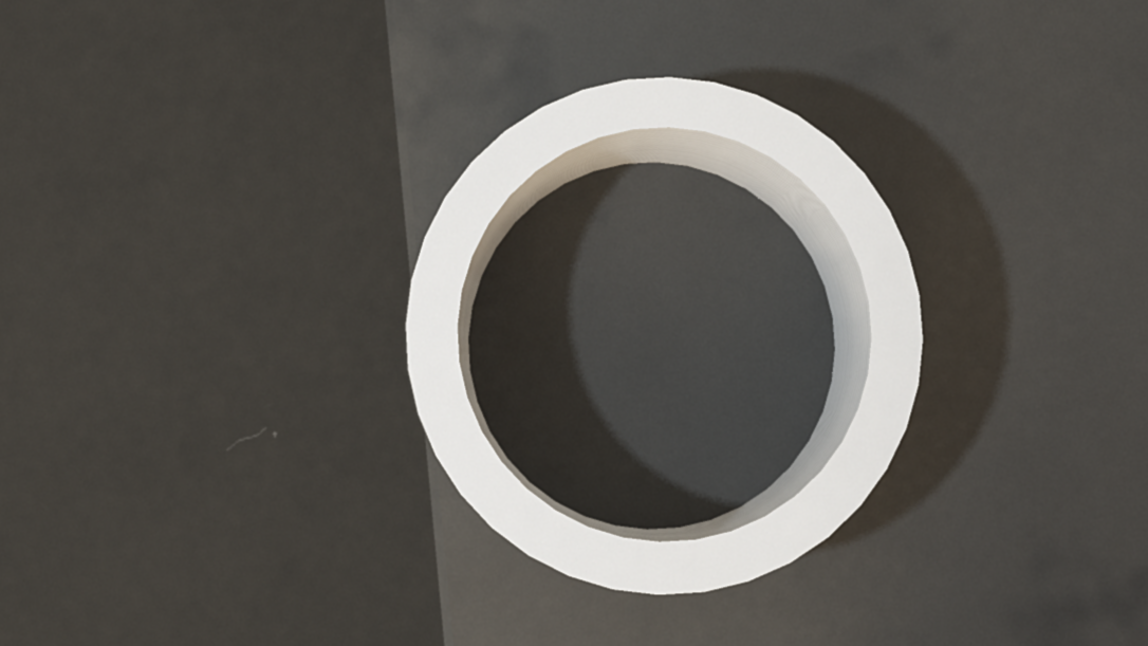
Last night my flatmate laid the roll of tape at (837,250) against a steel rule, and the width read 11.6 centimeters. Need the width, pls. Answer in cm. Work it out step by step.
True size ≈ 11.6 cm (from the question)
No estimate is needed, so the answer is 11.6 cm.
